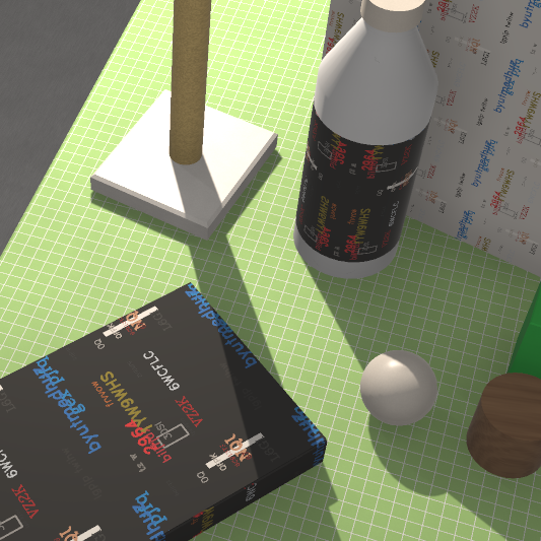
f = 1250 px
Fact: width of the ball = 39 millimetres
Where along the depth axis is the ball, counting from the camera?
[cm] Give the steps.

Real size ≈ 3.9 cm (given)
Edges: (360, 388), (436, 388)
Size in pixels = 436 - 360 = 76 px
Depth = focal length * real size / size in pixels = 1250 * 3.9 / 76 = 64.1 cm
